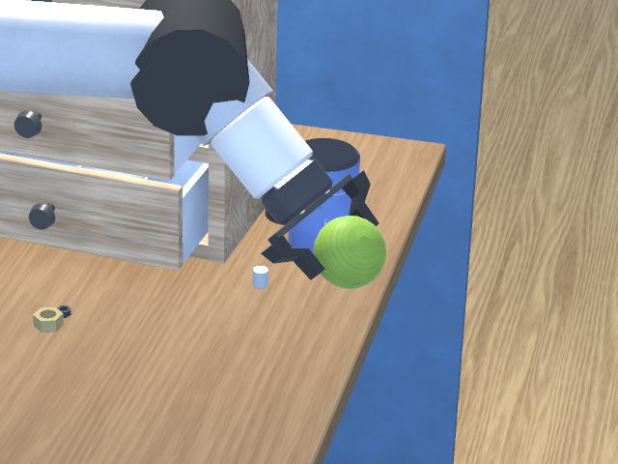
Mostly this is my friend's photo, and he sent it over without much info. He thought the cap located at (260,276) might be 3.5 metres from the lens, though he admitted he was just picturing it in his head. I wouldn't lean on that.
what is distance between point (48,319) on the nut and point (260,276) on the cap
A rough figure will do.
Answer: Around 0.2 metres.
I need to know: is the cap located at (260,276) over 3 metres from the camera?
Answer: No.
